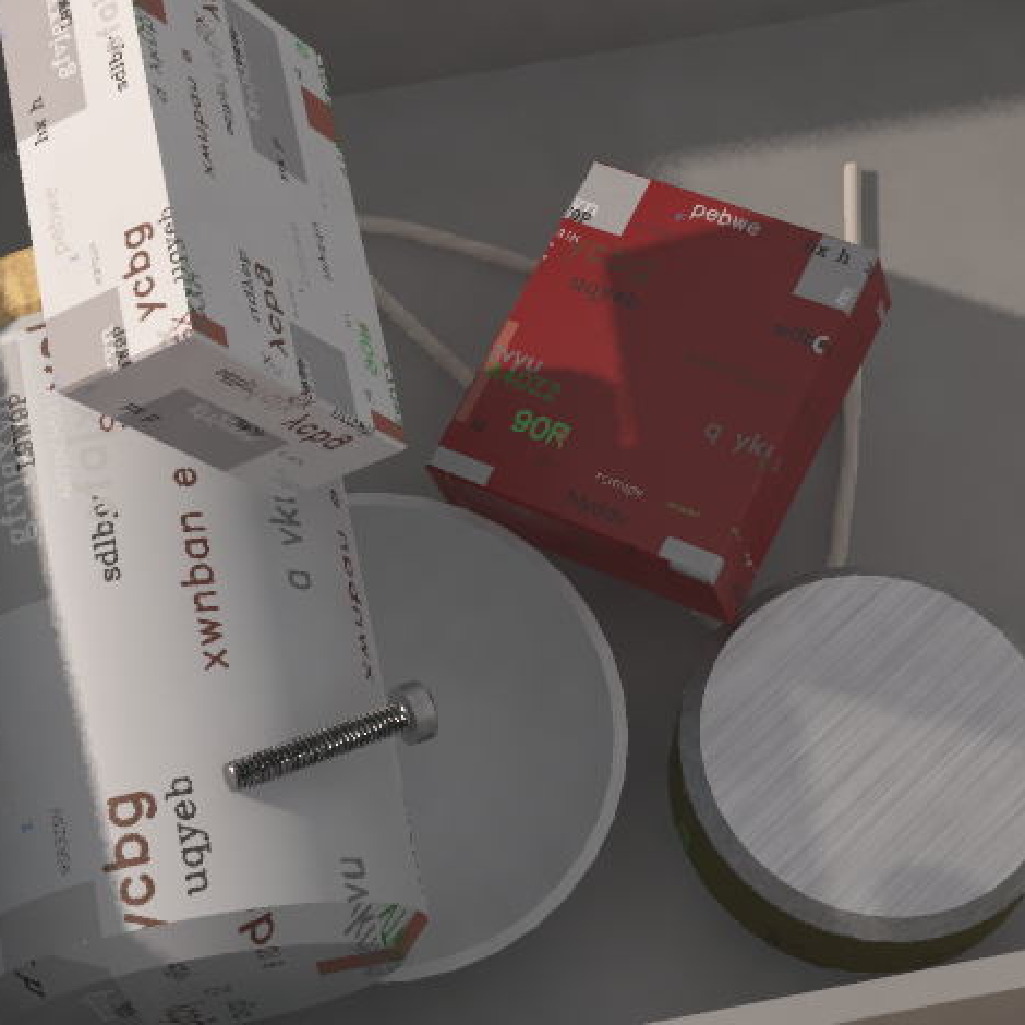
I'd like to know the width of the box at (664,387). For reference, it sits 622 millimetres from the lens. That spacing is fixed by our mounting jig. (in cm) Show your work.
Depth = 62.2 cm (given)
Edges: (514, 303), (815, 453)
Apparent size = √((815 − 514)² + (453 − 303)²) = 336 px
Focal length ≈ 2630 px
True size = depth × apparent size / focal length = 62.2 × 336 / 2630 = 7.9 cm
